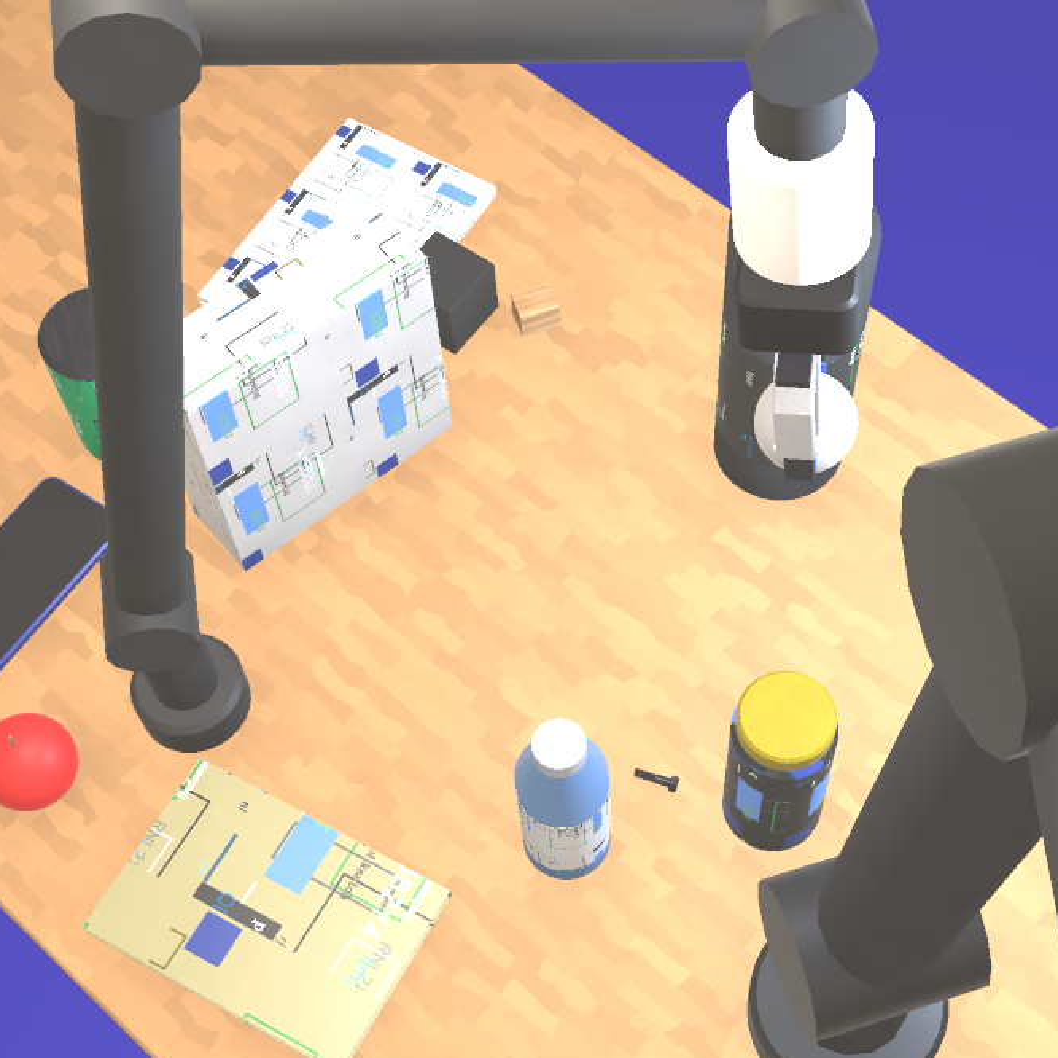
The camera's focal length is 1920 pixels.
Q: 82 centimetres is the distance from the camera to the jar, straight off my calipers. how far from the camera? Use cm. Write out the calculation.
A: Depth ≈ 82.0 cm (given)
There's nothing to calculate: the depth is 82.0 cm.
